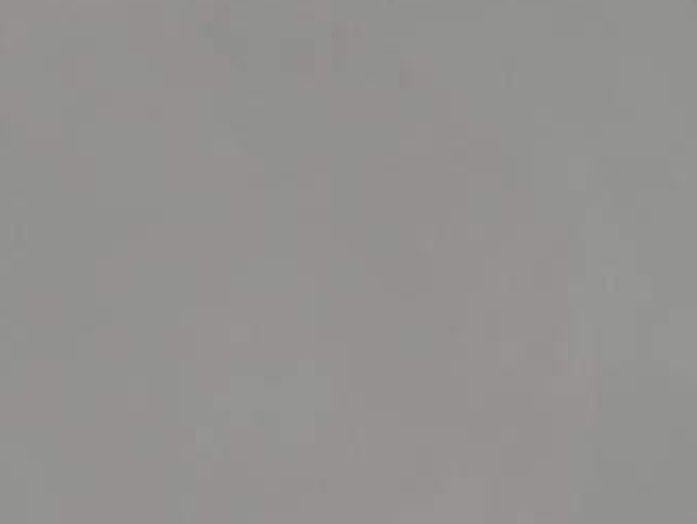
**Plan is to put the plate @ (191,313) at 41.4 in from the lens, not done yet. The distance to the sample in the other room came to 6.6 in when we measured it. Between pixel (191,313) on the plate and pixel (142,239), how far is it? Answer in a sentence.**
A string stretched from pixel (191,313) on the plate to pixel (142,239) would measure 0.5 in.

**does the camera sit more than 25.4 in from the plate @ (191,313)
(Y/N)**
N

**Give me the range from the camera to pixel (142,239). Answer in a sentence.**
The depth of pixel (142,239) is 13.2 in.

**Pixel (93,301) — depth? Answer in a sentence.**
The distance between the lens and pixel (93,301) is 13.1 in.

